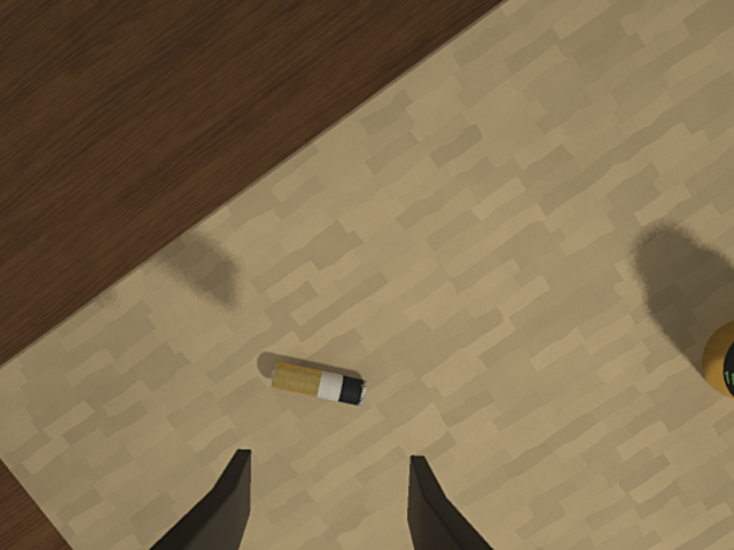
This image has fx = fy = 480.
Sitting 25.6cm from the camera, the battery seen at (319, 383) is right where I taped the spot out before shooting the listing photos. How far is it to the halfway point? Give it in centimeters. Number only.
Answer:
12.8
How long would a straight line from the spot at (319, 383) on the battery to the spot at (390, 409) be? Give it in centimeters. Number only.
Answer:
4.6
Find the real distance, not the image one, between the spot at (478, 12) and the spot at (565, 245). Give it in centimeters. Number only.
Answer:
96.3
